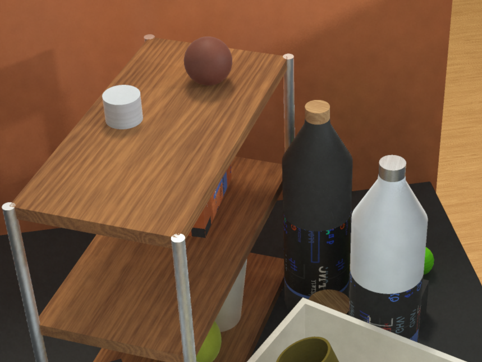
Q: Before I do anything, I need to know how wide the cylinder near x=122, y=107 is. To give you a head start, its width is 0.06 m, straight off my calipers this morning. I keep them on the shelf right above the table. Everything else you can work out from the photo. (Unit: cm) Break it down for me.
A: Real size = 6.0 cm (as stated)
Answer: 6.0 cm
